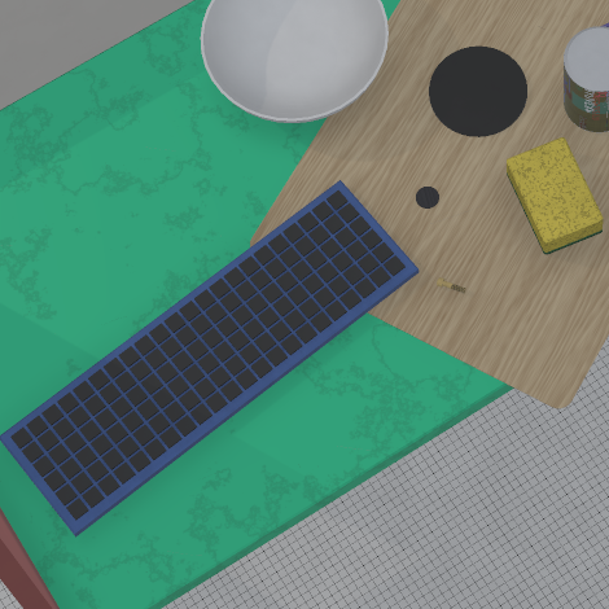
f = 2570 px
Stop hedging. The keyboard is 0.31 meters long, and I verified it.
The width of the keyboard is 0.09 meters.
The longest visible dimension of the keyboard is 0.31 meters.
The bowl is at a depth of 1.97 meters.
